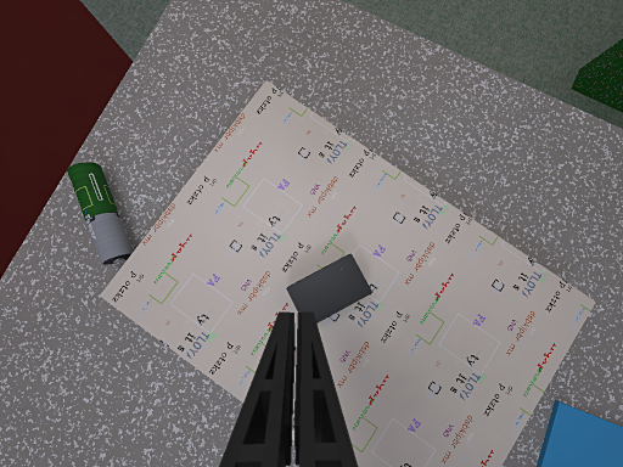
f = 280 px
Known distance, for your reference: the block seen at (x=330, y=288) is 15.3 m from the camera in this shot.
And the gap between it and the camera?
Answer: I think there's been a mix-up: it looks like 15.3 cm, not 15.3 m.
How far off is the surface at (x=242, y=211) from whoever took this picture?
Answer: Maybe 17.1 cm.
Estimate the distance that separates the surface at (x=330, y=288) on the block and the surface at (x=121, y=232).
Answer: Estimated: 13.7 cm.
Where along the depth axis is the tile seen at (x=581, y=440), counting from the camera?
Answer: Roughly 17.7 cm from the viewpoint.
